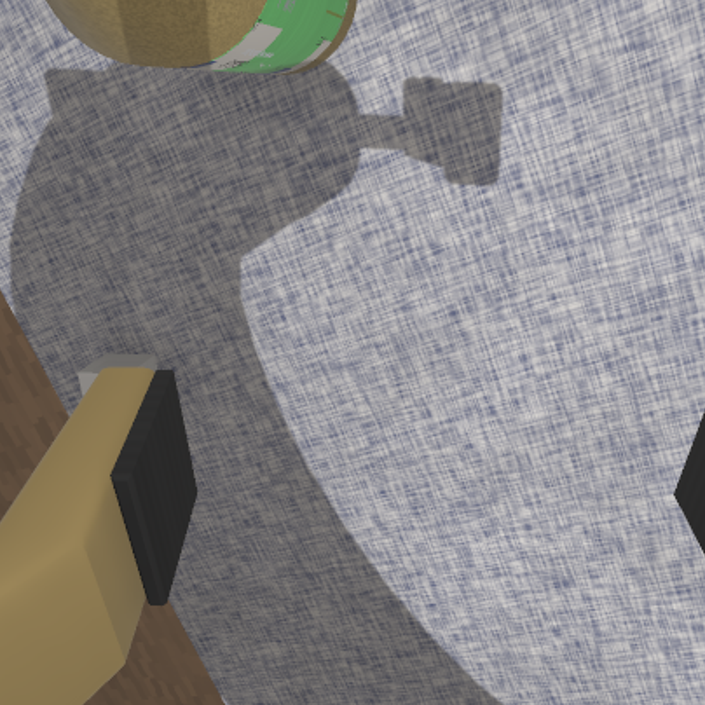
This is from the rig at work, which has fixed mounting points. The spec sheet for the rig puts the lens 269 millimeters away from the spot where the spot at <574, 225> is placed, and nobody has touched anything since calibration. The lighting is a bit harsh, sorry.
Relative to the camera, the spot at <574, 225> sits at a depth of 269 millimeters.
